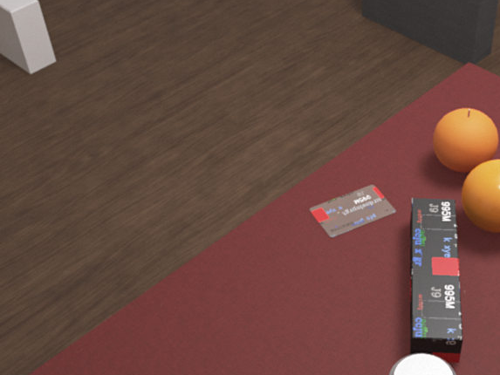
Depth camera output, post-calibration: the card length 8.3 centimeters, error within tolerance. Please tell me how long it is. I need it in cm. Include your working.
Actual size = 8.3 cm (your figure)
No estimate is needed, so the answer is 8.3 cm.
